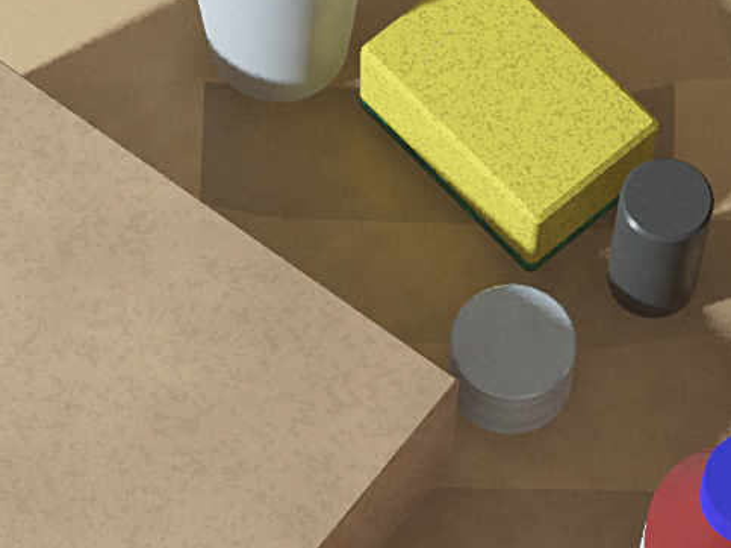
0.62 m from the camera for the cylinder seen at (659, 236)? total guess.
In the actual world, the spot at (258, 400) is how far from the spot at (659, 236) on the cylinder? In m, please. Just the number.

0.139

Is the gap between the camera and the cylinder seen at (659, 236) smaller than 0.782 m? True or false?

false

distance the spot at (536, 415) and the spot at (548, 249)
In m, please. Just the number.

0.061

